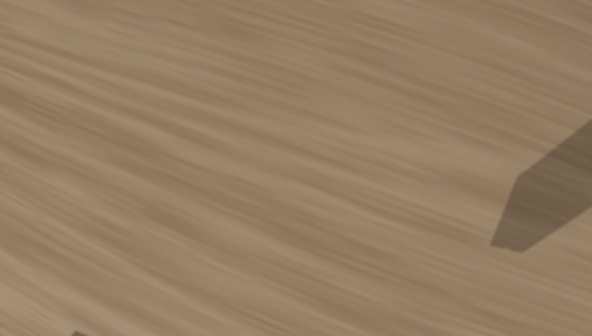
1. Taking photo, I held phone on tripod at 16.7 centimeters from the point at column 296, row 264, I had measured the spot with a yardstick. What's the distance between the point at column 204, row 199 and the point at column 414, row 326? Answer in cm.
Straight line: 7.5cm.
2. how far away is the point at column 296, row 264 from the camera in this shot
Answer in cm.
The camera is 16.7cm from the point at column 296, row 264.
